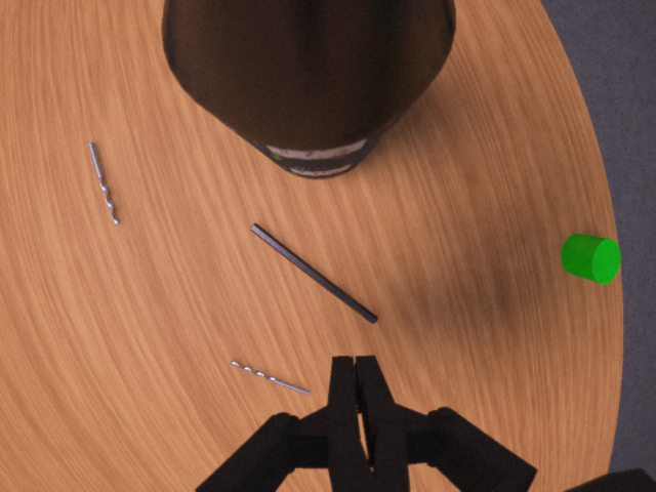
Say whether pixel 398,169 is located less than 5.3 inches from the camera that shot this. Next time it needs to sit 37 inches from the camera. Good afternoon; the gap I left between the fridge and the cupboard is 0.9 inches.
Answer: no
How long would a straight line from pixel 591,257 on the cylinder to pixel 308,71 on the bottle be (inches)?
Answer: 7.3
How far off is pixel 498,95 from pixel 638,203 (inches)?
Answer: 64.6
